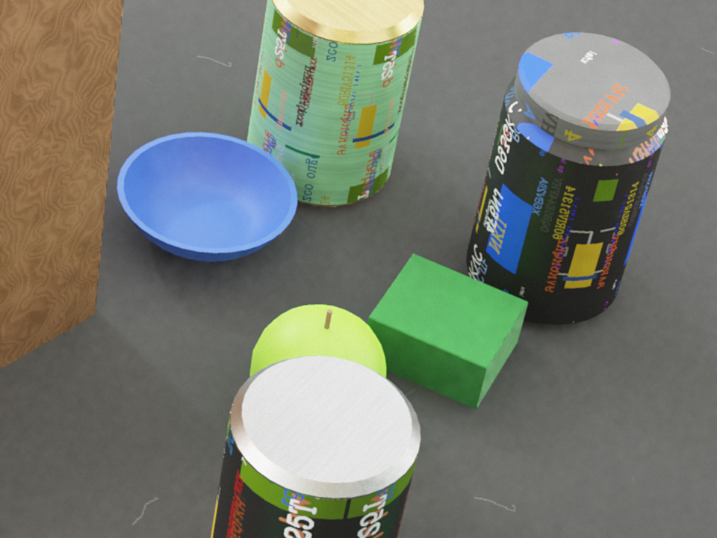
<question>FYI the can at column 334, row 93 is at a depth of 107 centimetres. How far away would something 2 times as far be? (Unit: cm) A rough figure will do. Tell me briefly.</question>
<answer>That comes to 214 centimetres.</answer>
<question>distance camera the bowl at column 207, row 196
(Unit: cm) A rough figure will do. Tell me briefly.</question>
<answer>The bowl at column 207, row 196 is at a depth of 111 centimetres.</answer>
